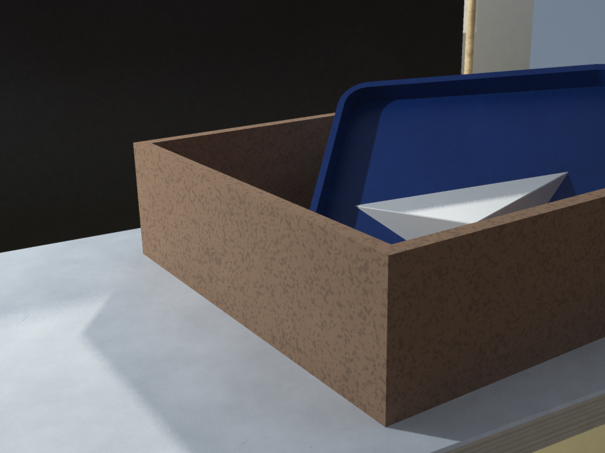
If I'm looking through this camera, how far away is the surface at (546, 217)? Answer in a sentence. It's roughly 21.8 inches from the lens.
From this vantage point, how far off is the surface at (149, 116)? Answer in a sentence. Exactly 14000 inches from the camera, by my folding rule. It looks closer to 45.3 inches, so I'd double-check that 14000 inches.
